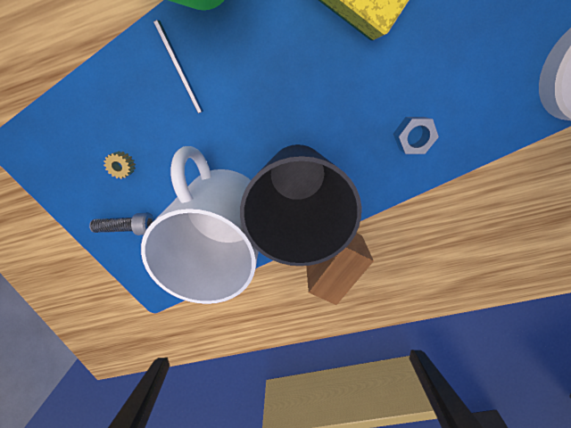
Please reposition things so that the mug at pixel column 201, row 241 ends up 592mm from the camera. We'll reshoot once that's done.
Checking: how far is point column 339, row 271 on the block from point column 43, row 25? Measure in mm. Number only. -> 351
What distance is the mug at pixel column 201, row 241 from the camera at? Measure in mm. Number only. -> 312
